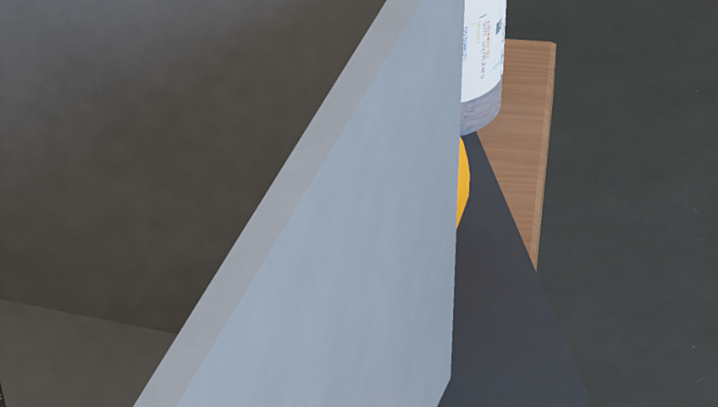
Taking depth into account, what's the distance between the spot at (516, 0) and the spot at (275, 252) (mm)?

2052

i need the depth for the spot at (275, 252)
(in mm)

694

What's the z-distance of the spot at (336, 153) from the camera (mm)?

735

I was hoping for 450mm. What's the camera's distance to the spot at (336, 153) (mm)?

735

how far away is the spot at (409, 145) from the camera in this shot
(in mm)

814

